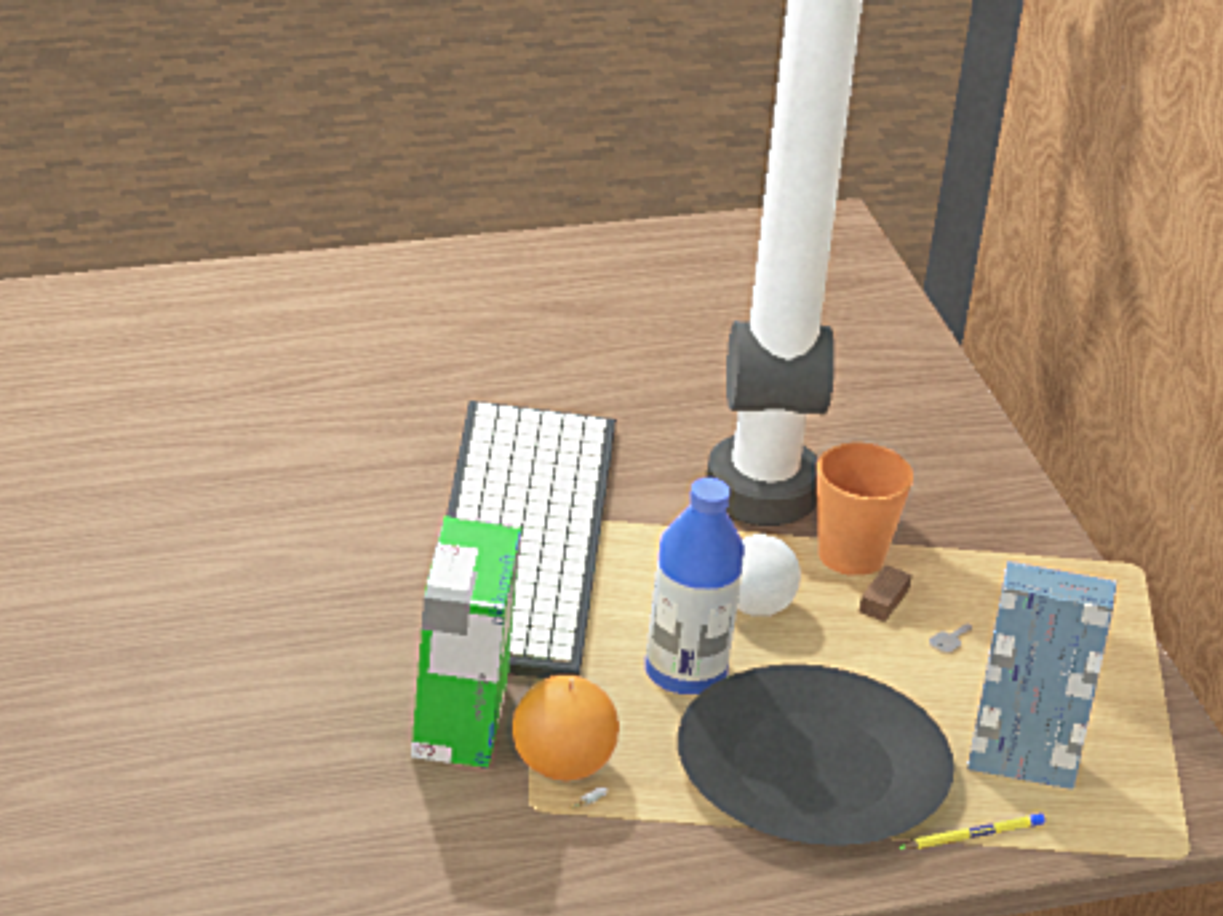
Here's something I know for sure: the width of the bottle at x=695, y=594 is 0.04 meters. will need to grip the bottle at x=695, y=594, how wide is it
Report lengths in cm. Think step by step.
Physical size ≈ 4.0 cm (as stated)
So the width is 4.0 cm.
